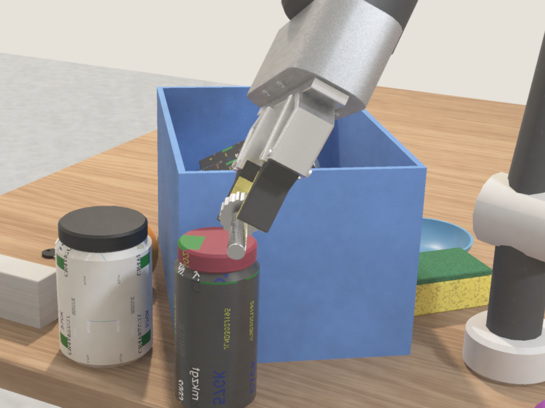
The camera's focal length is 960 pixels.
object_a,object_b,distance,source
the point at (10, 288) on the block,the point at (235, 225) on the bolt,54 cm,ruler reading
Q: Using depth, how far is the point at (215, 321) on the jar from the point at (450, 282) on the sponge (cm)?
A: 39.5 cm
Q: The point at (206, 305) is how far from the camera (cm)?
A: 93.5 cm
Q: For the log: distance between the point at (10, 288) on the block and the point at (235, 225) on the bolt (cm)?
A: 54 cm
